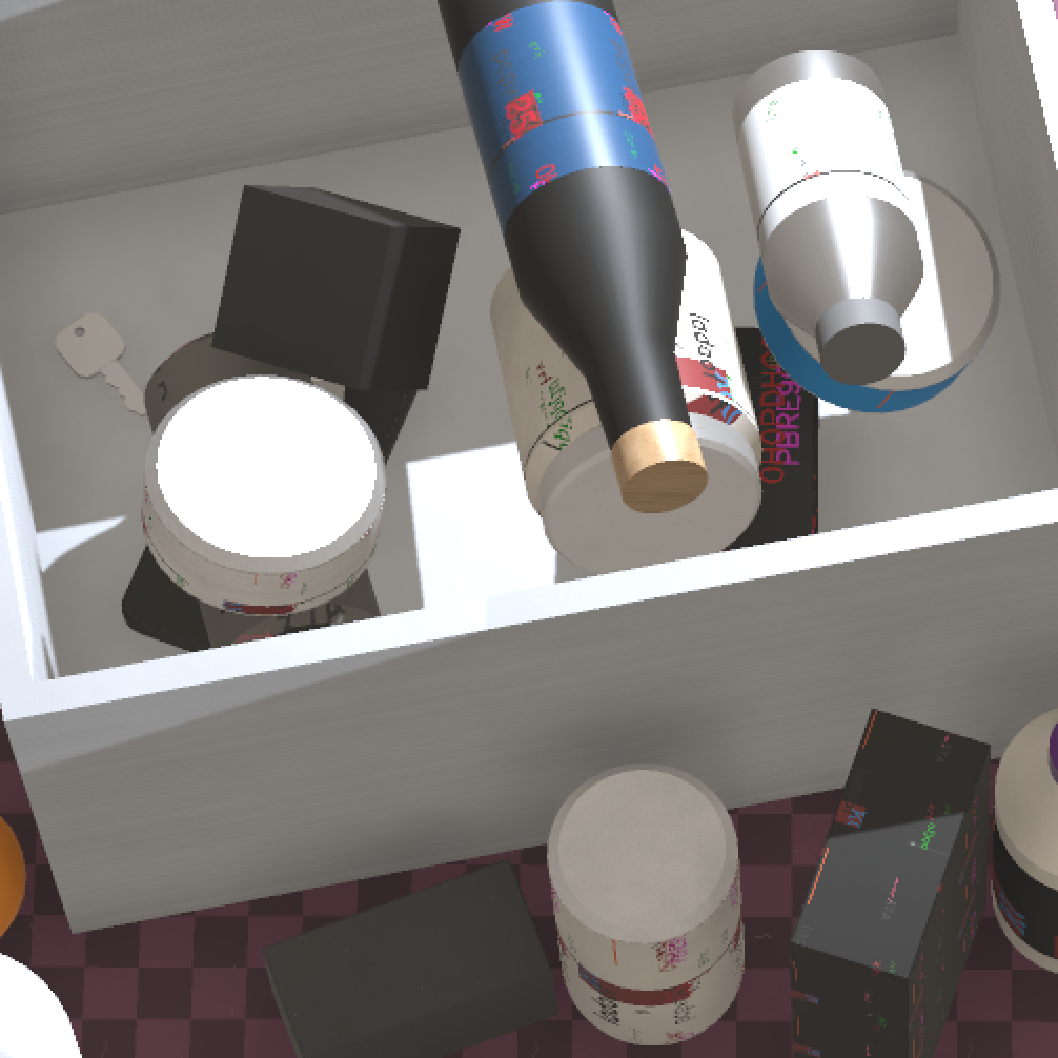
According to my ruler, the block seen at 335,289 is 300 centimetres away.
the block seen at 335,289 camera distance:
300 centimetres
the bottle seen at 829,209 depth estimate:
294 centimetres
